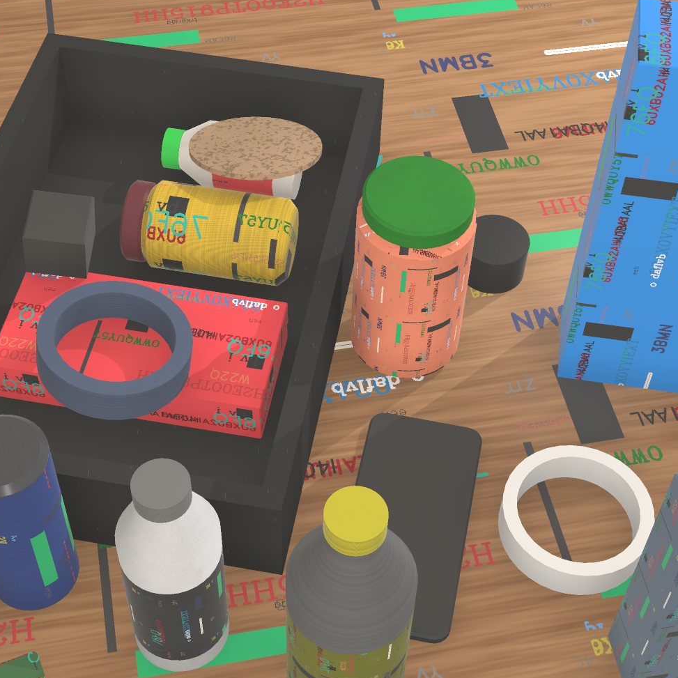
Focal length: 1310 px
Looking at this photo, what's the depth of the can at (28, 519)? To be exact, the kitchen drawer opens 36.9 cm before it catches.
Approx. 70.6 cm.
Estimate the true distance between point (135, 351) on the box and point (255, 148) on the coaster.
Approx. 17.9 cm.
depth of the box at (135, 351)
Approx. 85.9 cm.
